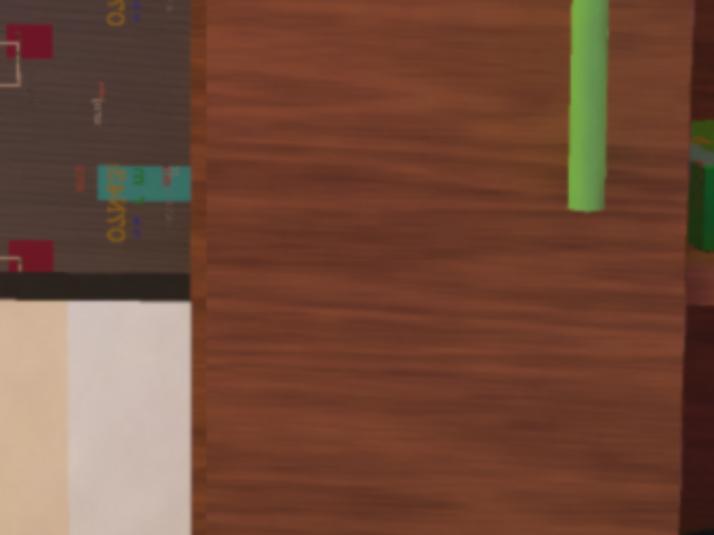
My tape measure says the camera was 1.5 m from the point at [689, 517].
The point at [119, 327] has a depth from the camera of 3.4 m.
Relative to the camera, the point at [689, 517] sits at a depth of 1.5 m.
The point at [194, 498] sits 1.3 m from the camera.
